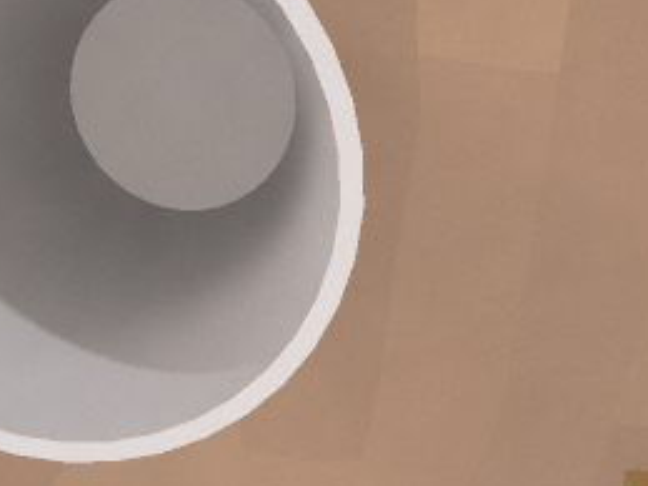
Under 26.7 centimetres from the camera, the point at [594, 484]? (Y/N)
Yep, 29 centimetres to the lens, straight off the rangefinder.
N

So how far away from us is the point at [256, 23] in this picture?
25.9 centimetres

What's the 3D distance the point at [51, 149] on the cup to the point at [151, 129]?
2.8 centimetres

